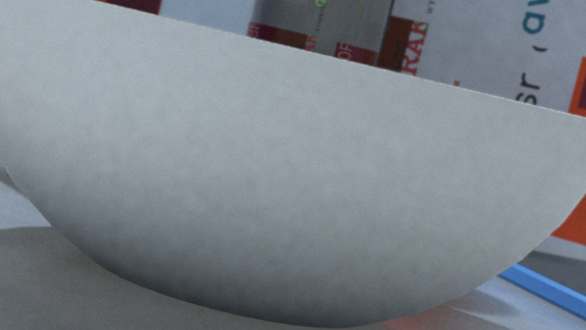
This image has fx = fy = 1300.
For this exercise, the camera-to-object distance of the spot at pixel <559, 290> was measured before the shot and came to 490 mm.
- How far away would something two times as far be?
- 980 mm
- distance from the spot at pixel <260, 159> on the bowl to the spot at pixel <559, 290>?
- 233 mm
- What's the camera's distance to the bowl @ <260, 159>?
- 289 mm
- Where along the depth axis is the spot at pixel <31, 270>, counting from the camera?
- 333 mm
